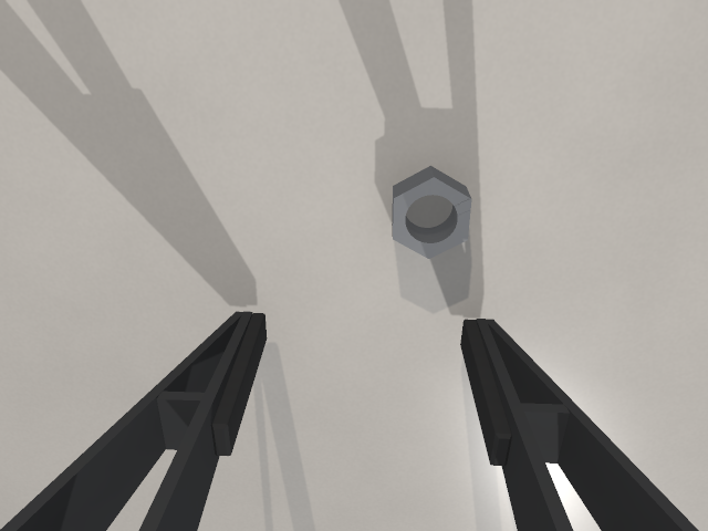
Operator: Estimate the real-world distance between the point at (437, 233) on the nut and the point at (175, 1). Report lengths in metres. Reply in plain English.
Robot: Straight-line distance, the point at (437, 233) on the nut to the point at (175, 1): 0.056 m.
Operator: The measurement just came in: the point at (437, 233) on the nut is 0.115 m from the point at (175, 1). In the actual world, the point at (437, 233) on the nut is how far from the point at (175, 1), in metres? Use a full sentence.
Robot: The vector from the point at (437, 233) on the nut to the point at (175, 1) has a length of 0.115 m.
